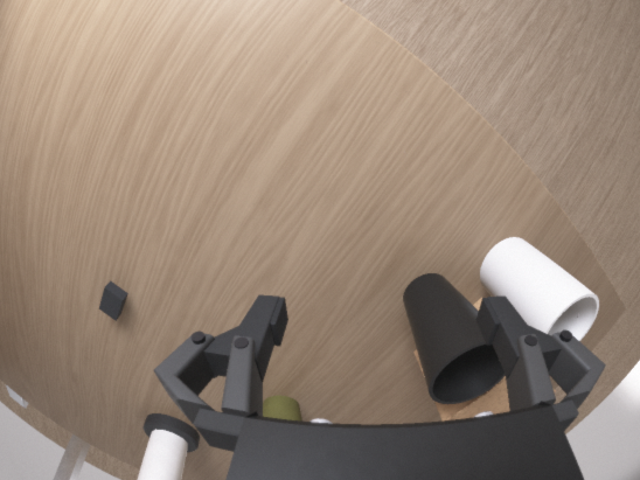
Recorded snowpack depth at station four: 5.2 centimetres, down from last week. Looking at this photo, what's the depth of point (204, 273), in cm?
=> 26.2
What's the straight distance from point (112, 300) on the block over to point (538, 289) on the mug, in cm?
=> 38.9
